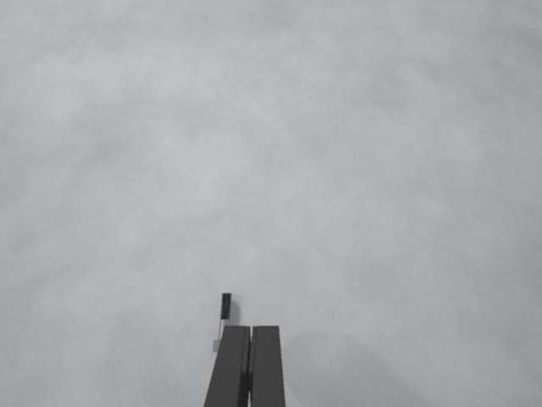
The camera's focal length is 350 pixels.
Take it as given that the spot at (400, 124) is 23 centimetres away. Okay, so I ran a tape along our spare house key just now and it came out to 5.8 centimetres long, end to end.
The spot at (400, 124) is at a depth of 23 centimetres.
